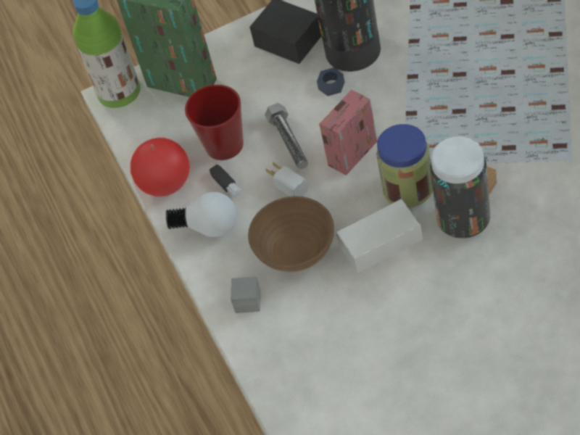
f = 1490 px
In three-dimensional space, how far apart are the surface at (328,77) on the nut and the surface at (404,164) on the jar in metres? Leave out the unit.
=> 0.26
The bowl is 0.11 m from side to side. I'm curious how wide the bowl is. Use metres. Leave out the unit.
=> 0.11
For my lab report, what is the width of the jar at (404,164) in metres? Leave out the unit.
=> 0.07
